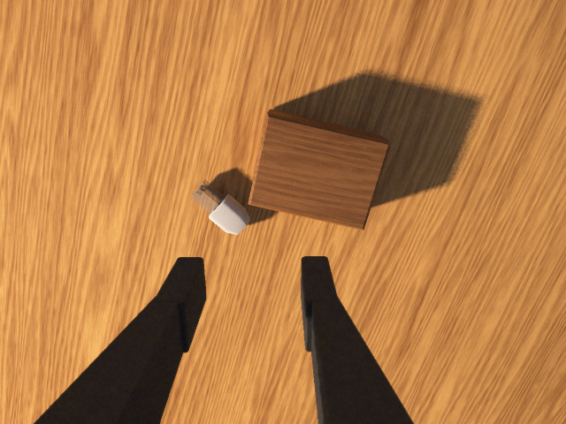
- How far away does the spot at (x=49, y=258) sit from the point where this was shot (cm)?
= 25
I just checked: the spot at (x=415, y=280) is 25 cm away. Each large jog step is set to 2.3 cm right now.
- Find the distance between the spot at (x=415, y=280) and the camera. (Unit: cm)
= 25
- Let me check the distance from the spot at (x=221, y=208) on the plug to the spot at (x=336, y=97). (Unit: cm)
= 8.8
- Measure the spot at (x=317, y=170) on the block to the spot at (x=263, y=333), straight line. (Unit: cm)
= 12.6
